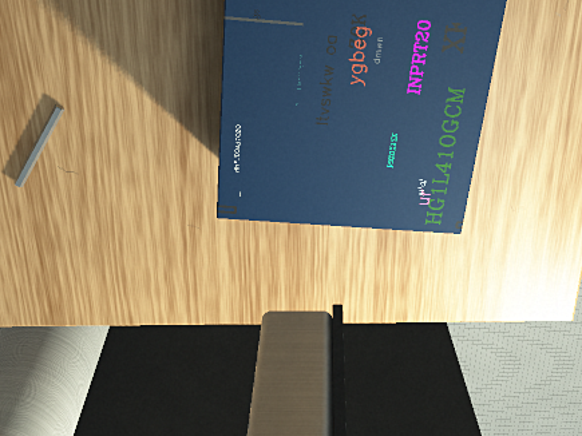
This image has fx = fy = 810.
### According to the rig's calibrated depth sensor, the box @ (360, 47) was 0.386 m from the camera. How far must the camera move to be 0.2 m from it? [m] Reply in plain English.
It works out to 0.186 m.

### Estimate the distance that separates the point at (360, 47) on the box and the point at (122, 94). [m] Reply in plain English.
0.155 m

